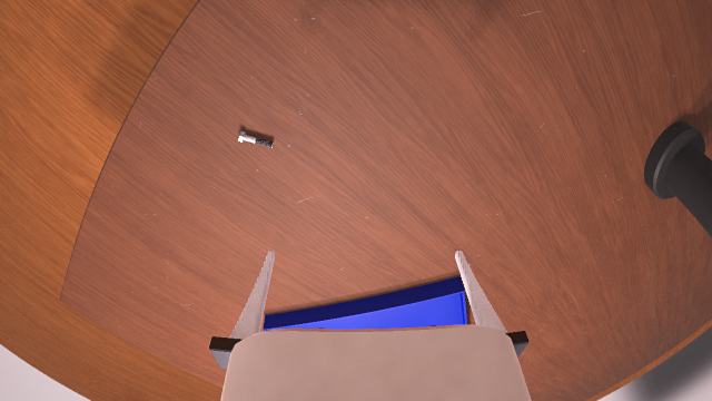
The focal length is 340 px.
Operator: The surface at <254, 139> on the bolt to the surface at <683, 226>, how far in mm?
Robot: 554
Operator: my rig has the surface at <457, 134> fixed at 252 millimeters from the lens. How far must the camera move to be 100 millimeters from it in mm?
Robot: 152
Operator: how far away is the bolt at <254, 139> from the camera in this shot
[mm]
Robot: 244
